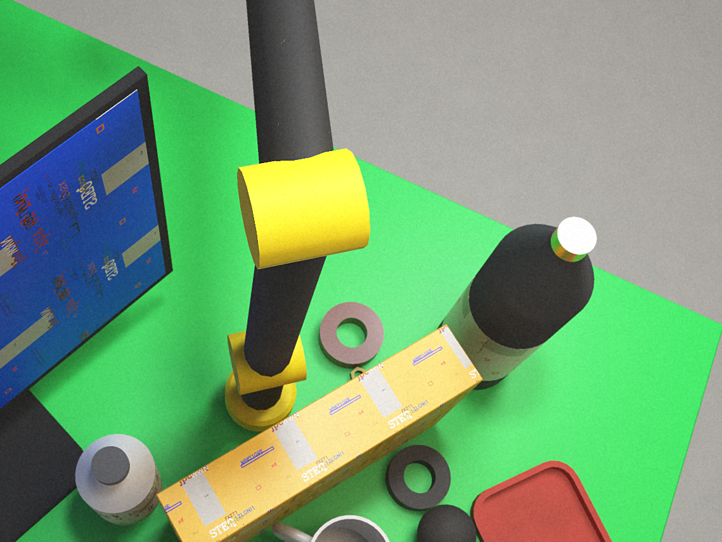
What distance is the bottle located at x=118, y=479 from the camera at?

0.751 metres

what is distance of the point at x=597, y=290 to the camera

1.037 metres

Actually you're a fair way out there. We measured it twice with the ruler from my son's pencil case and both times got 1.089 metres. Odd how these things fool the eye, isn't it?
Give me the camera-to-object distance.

1.089 metres

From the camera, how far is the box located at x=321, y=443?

0.781 metres

